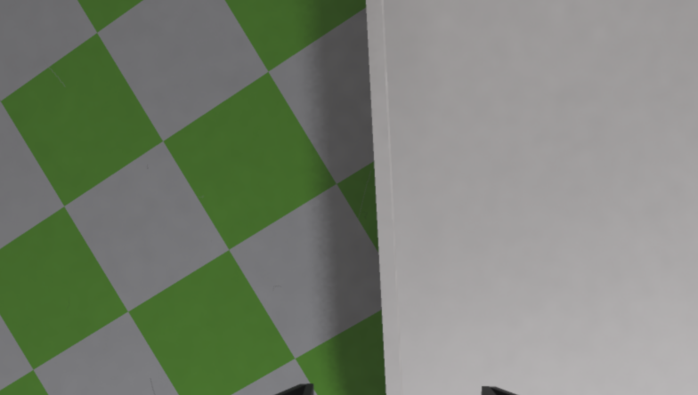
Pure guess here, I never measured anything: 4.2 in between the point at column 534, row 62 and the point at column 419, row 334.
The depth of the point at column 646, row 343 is 8 in.
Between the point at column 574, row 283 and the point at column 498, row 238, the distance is 1.4 in.
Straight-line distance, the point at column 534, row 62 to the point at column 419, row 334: 4.7 in.
